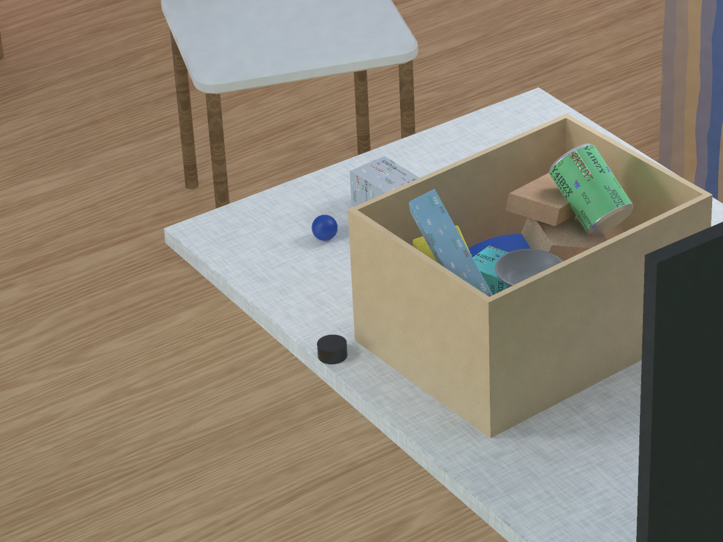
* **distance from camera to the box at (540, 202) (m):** 3.19
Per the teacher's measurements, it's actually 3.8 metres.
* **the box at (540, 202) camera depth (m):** 3.8
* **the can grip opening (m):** 0.08
